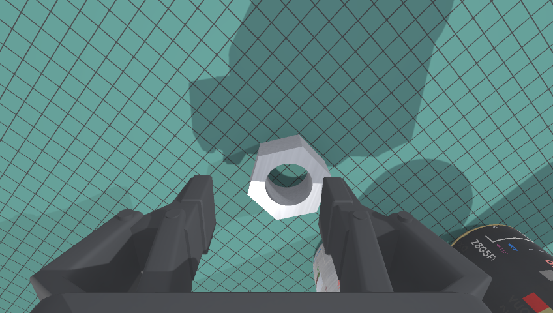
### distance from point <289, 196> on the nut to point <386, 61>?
About 3.4 inches.

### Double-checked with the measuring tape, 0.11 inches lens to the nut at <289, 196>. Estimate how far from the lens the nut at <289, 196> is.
I think there's been a mix-up: it looks like 6 inches, not 0.11 inches.

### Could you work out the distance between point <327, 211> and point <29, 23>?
About 6.5 inches.

